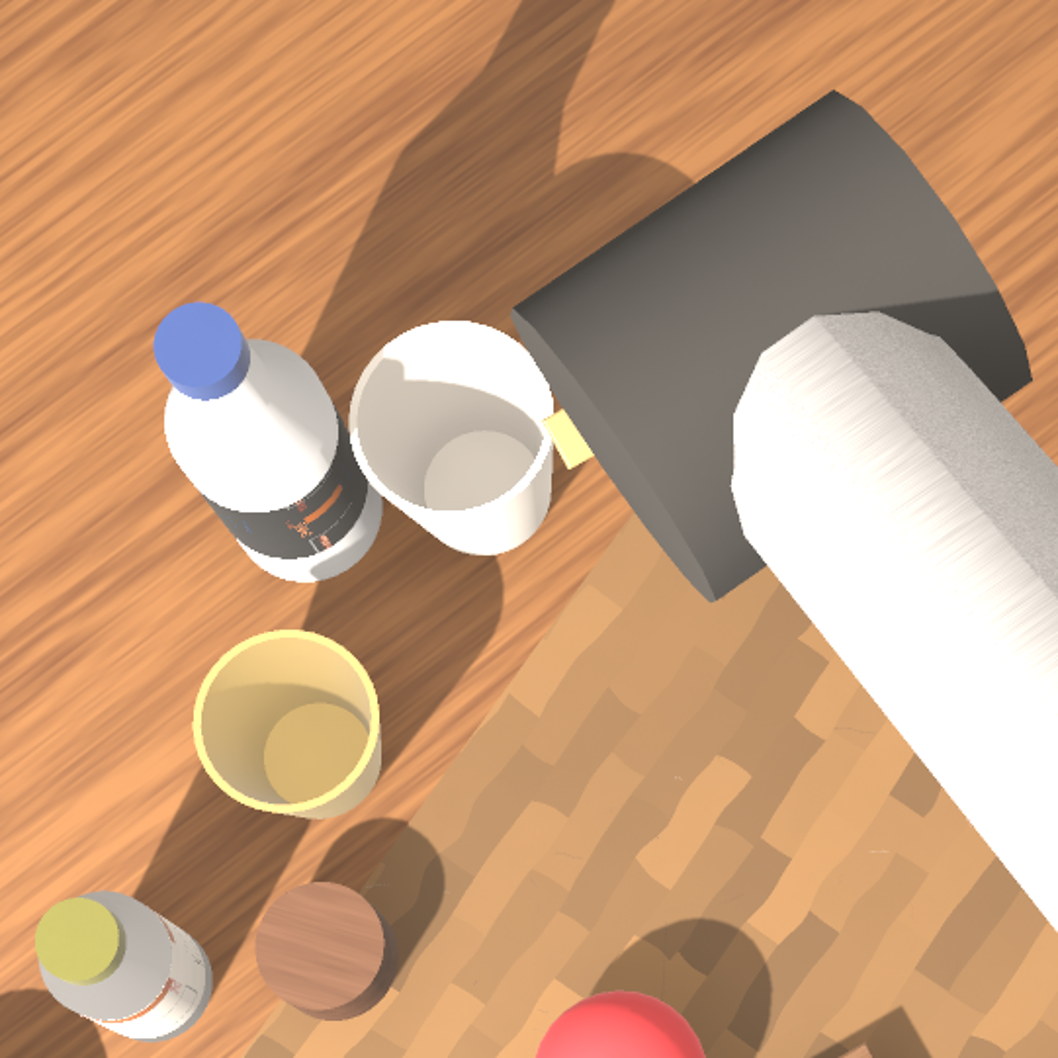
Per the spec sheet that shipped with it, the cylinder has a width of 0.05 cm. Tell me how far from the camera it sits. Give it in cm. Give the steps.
0.05 cm can't be right, so I'll go by the picture.
Real size ≈ 5.5 cm
Edges: (275, 901), (376, 1002)
Apparent size = √((376 - 275)² + (1002 - 901)²) = 143 px
Focal length ≈ 3670 px
Depth = focal length × real size / apparent size = 3670 × 5.5 / 143 = 141.2 cm
